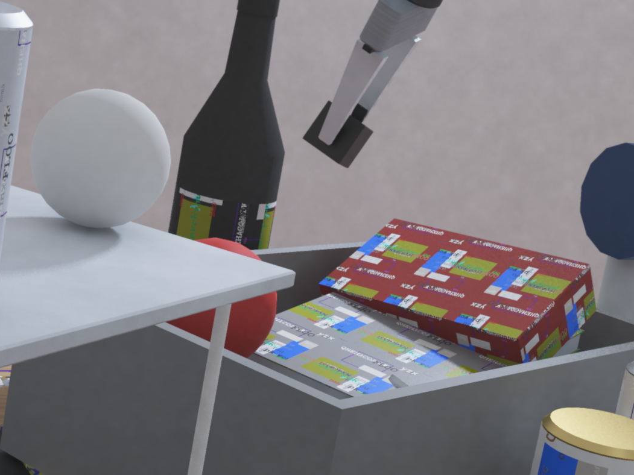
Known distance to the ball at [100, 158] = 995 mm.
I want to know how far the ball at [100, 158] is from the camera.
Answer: 995 mm.
